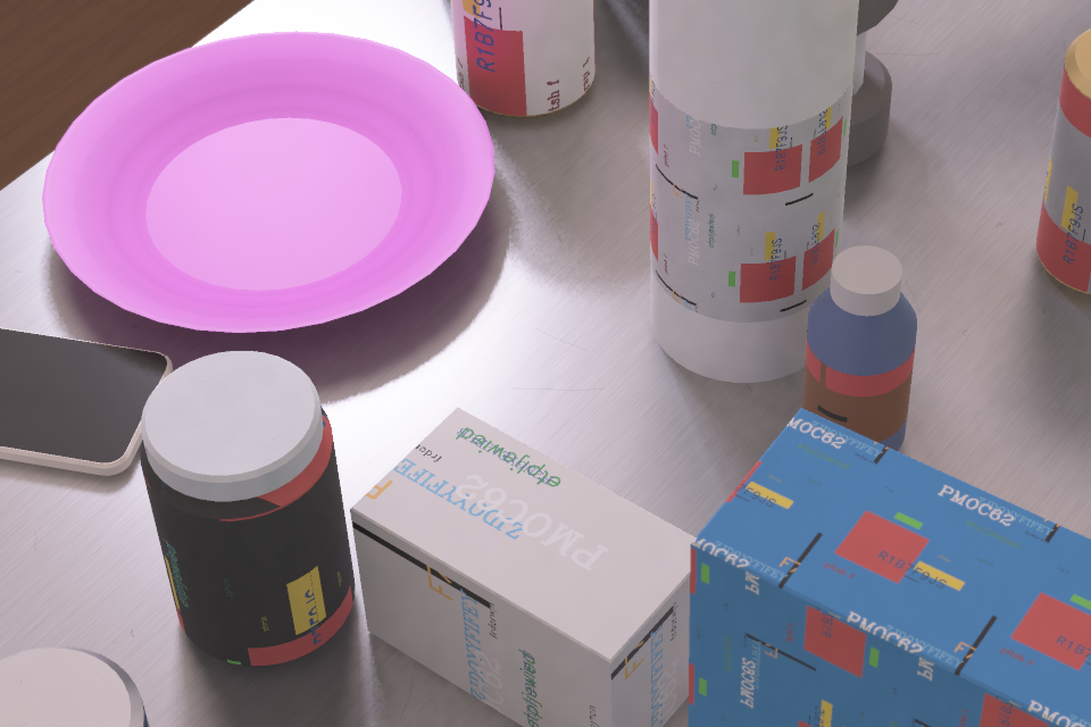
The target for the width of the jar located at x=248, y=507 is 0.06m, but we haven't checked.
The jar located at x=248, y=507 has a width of 0.07m.
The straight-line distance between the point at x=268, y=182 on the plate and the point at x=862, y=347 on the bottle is 0.35m.
